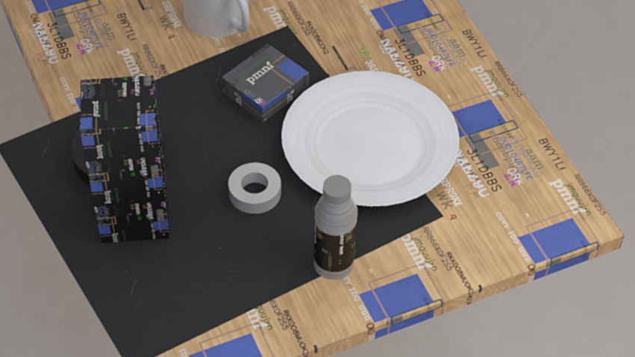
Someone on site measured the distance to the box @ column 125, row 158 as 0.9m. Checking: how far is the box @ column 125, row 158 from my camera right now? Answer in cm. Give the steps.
Distance ≈ 90.0 cm (given)
No estimate is needed, so the answer is 90.0 cm.
